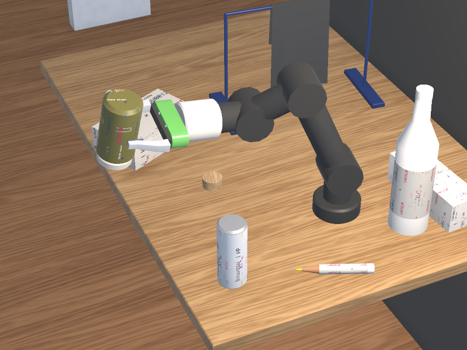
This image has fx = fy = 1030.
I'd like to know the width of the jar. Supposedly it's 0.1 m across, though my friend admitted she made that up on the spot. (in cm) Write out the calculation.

Distance ≈ 175.5 cm
Endpoints: (99, 126), (138, 132)
Size in pixels = sqrt((138 - 99)^2 + (132 - 126)^2) = 39 px
Actual size = distance * size in pixels / focal length = 175.5 * 39 / 1030 = 6.6 cm
